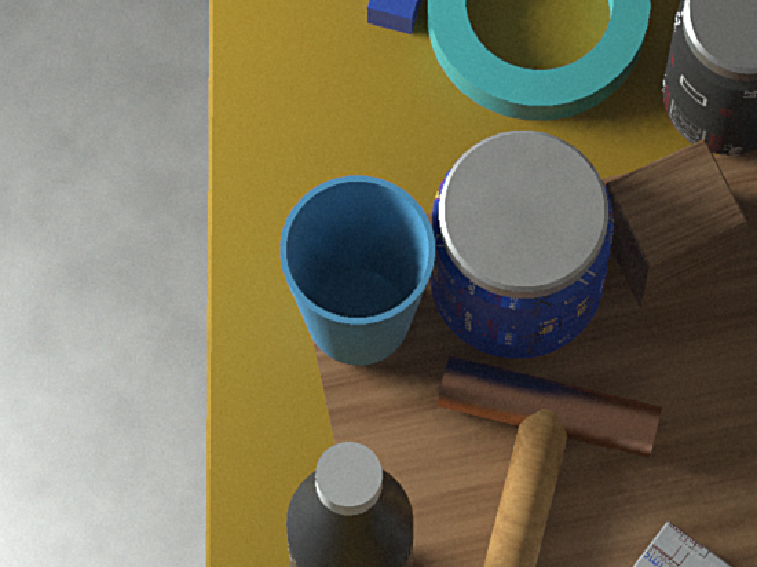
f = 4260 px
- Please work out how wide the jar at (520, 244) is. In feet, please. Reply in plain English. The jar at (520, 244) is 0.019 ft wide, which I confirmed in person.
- It looks closer to 0.3 ft, so I'd double-check that 0.019 ft.
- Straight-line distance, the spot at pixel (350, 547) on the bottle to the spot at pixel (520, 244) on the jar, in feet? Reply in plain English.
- I get 0.6 ft.
